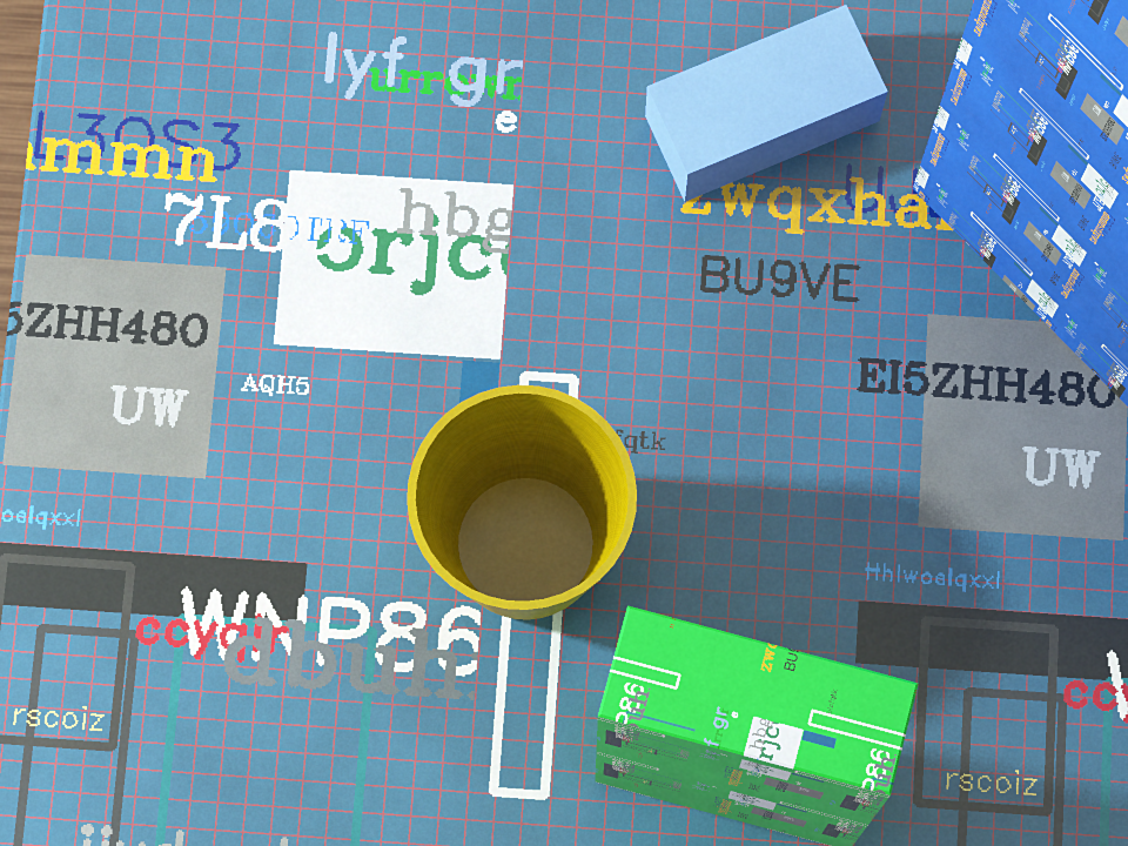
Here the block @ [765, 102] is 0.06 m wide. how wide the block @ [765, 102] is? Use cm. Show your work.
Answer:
Actual size ≈ 6.0 cm (as stated)
There's nothing to calculate: the width is 6.0 cm.
